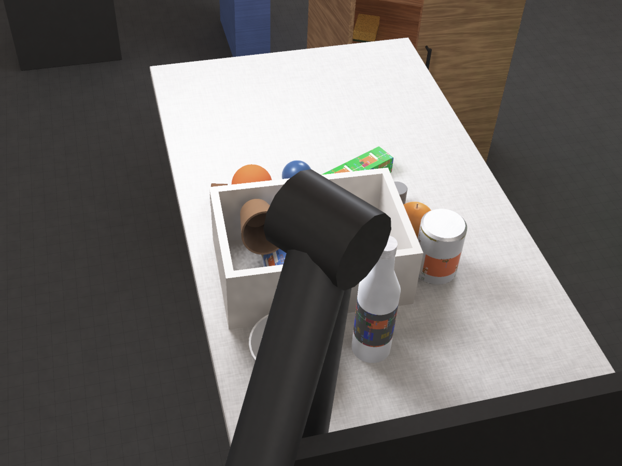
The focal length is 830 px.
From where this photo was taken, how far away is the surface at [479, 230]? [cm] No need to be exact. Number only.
146
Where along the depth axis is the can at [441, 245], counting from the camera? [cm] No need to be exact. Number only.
130
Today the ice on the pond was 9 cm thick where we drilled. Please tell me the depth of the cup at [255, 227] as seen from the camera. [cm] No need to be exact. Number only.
136
